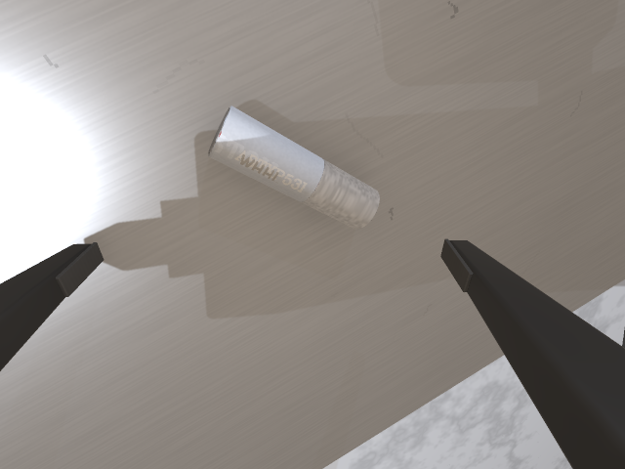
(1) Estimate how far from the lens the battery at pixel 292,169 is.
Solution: 8.4 cm.
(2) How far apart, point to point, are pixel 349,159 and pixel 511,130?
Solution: 6.5 cm.
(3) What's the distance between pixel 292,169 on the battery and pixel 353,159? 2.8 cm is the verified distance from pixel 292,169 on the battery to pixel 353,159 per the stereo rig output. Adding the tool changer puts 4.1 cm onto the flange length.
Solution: 2.8 cm.
